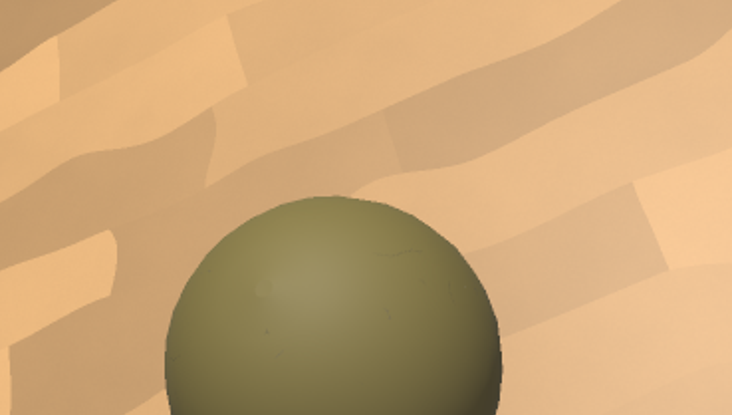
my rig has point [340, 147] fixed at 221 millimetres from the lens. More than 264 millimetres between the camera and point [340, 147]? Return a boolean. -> false
